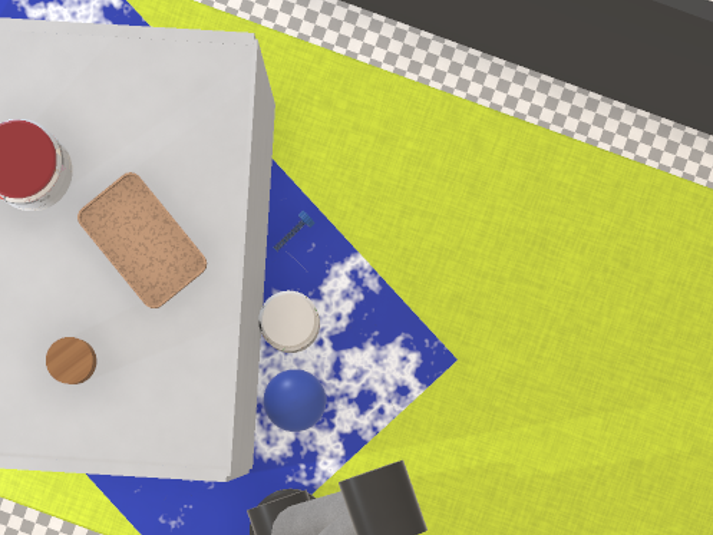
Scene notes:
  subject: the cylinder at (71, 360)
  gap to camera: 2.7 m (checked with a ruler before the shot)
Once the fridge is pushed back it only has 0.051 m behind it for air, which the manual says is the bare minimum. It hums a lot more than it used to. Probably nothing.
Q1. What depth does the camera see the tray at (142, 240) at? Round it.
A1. approx. 2.7 m

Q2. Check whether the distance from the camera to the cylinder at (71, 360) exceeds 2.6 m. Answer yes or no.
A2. yes

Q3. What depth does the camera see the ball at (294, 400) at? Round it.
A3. approx. 3.2 m

